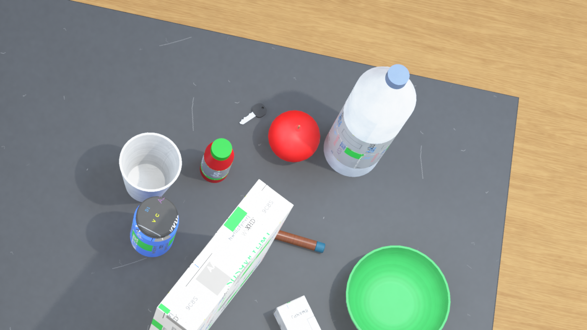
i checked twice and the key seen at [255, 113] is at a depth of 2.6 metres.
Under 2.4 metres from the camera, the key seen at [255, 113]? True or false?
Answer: false
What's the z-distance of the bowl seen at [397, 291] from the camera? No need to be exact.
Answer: approx. 2.5 metres
